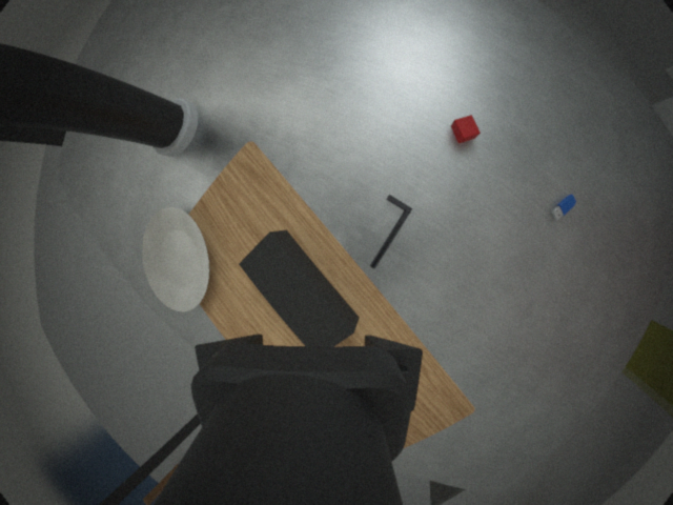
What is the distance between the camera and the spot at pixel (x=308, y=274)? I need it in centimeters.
The spot at pixel (x=308, y=274) sits about 25 cm away.

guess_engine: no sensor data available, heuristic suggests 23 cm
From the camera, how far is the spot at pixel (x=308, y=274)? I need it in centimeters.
Roughly 25 cm from the viewpoint.

